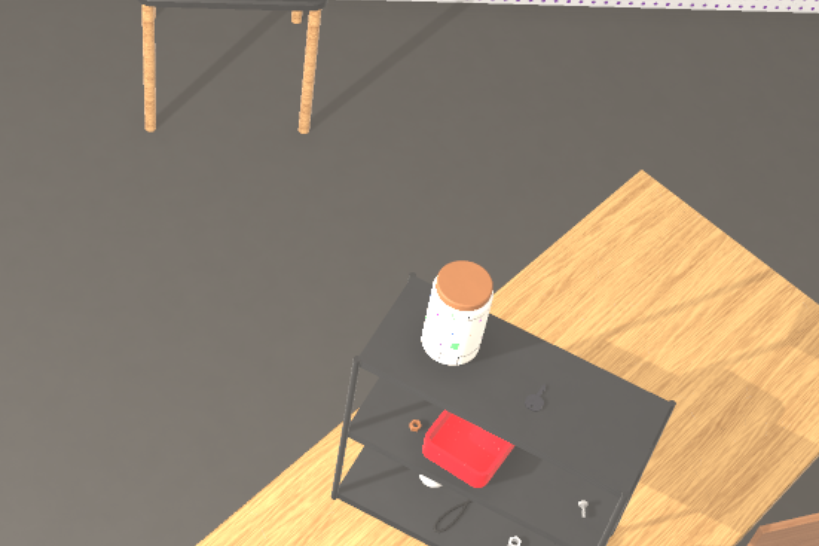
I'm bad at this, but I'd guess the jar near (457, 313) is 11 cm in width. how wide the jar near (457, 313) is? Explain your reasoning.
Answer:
Distance from the camera ≈ 231.8 cm
Edge pixels: (428, 306), (486, 319)
Size in the image = sqrt((486 - 428)^2 + (319 - 306)^2) = 59 px
Focal length ≈ 1640 px
Real size = distance from the camera * size in the image / focal length = 231.8 * 59 / 1640 = 8.3 cm
